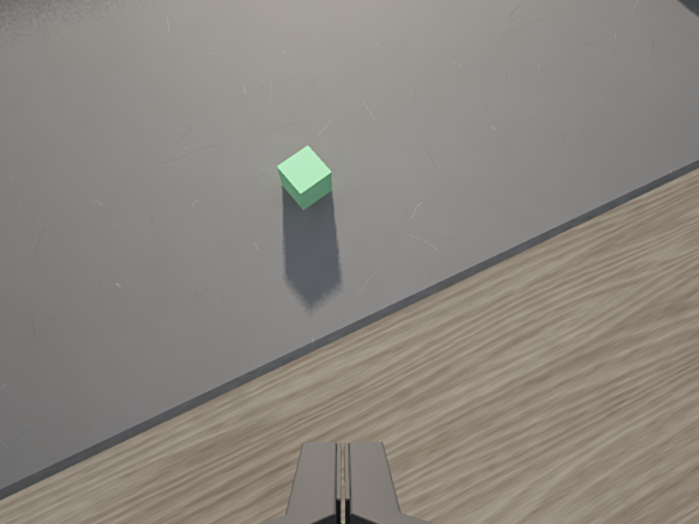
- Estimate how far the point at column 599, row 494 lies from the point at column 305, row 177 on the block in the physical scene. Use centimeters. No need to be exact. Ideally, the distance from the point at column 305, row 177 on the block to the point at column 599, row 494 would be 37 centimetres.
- 100 centimetres
